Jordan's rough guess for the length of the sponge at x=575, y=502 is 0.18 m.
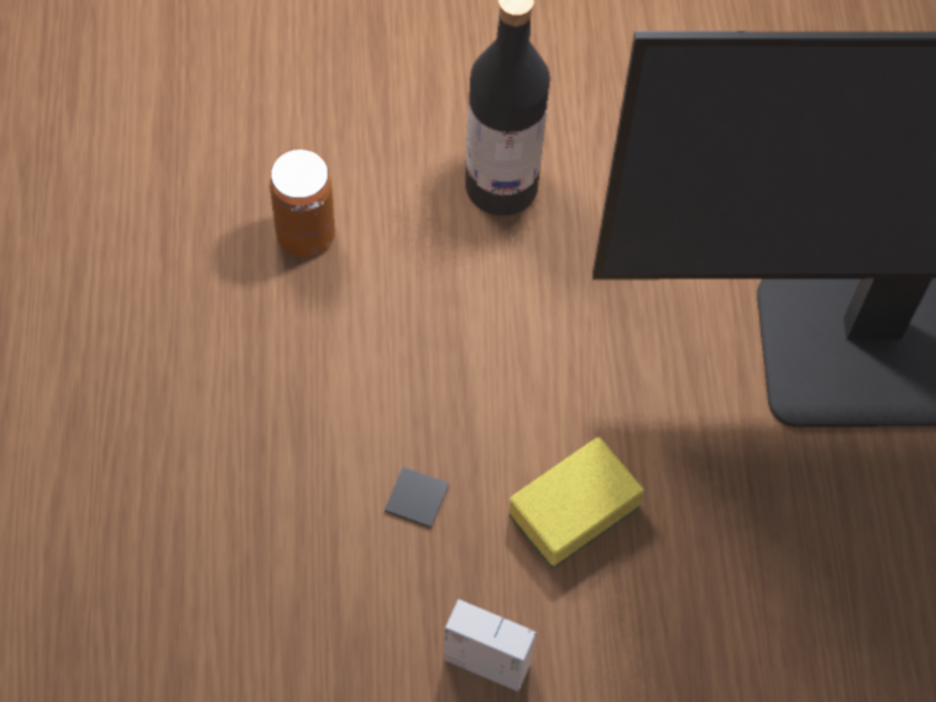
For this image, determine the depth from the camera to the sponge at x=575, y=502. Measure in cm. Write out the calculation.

Physical size ≈ 11.0 cm
Edge pixels: (527, 536), (624, 467)
Size in pixels = √((624 − 527)² + (536 − 467)²) = 119 px
Focal length ≈ 1830 px
Depth = focal length × physical size ÷ size in pixels = 1830 × 11.0 ÷ 119 = 169.2 cm
